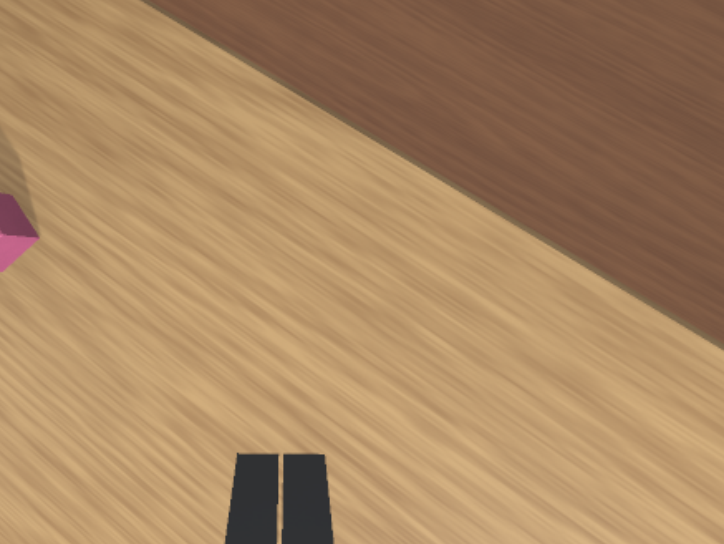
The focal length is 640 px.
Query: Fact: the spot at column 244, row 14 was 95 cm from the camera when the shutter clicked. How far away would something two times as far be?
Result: That would be 190 cm.
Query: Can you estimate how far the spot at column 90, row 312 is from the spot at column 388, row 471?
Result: Straight line: 13.1 cm.
